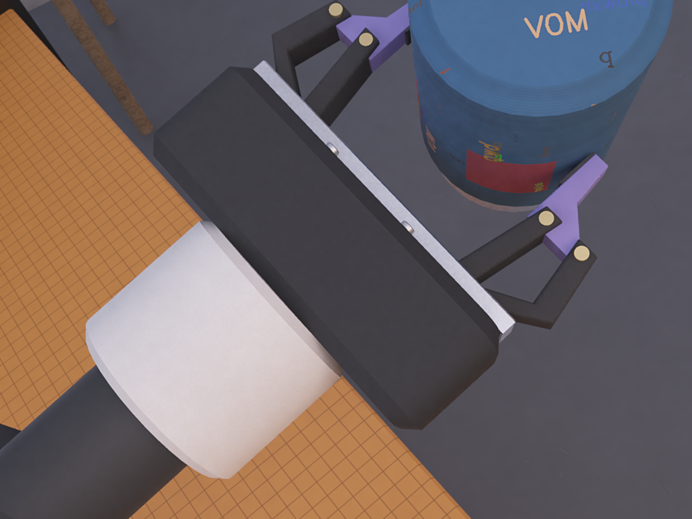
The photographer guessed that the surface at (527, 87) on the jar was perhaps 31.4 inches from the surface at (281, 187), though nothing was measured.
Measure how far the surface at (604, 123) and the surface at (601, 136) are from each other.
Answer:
Going straight from the surface at (604, 123) to the surface at (601, 136) covers 0.5 inches.
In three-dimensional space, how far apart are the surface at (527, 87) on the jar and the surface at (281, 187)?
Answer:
The vector from the surface at (527, 87) on the jar to the surface at (281, 187) has a length of 3.1 inches.
